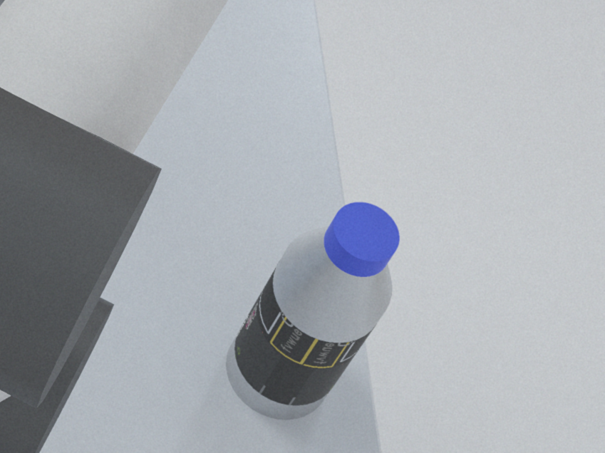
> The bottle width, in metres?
The bottle measures 0.051 metres across.
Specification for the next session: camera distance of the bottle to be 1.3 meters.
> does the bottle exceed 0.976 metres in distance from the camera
No.
